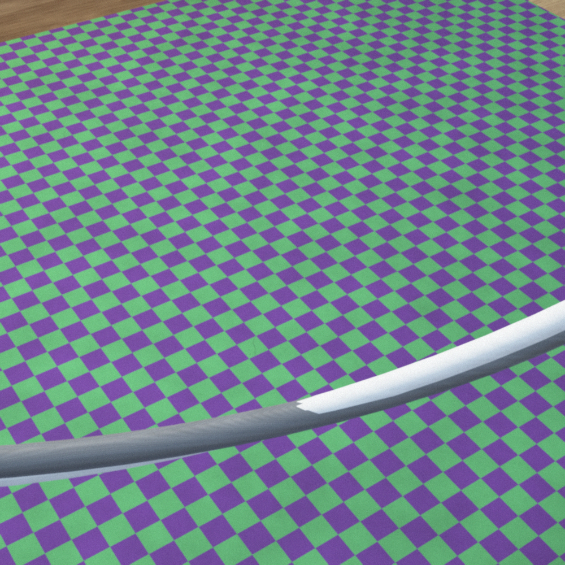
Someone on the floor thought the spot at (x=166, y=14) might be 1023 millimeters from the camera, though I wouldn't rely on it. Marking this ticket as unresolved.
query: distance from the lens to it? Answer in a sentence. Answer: The spot at (x=166, y=14) sits about 1138 millimeters away.
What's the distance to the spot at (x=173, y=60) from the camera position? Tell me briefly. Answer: Close to 1050 millimeters.
